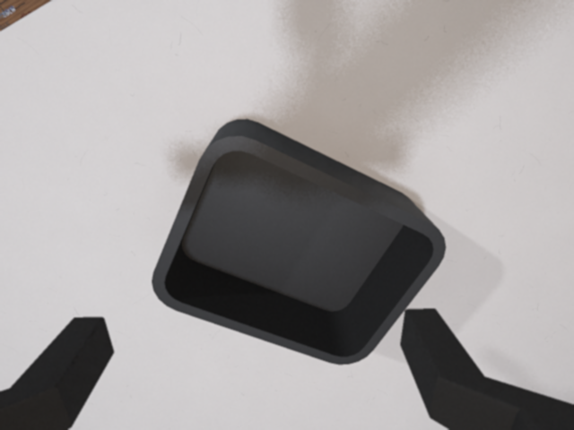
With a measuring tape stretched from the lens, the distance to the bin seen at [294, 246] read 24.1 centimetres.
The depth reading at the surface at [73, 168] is 21.4 centimetres.
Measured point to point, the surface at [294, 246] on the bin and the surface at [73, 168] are 14.5 centimetres apart.
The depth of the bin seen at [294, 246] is 24.1 centimetres.
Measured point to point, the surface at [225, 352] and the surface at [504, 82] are 26.5 centimetres apart.
